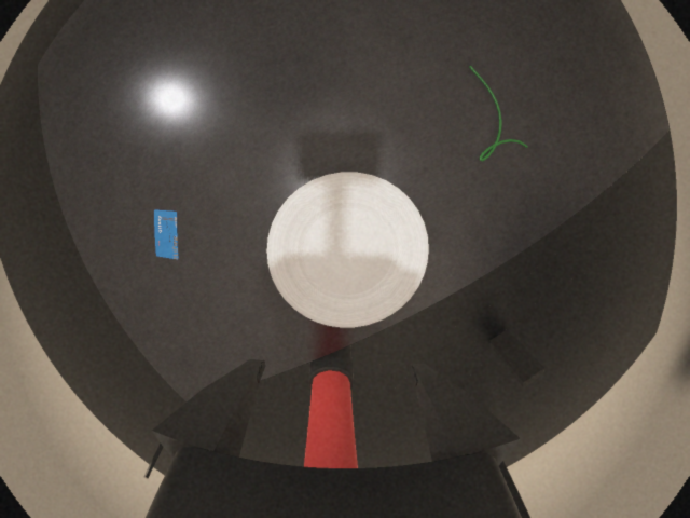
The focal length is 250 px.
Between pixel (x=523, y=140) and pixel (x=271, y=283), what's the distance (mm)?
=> 511 mm
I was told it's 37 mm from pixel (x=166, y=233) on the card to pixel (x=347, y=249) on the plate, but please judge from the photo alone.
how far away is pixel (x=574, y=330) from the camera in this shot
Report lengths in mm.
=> 1558 mm
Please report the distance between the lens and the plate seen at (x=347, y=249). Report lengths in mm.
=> 387 mm
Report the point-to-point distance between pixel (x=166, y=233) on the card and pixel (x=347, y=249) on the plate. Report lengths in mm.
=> 320 mm
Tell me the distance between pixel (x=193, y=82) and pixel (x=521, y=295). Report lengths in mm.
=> 1874 mm
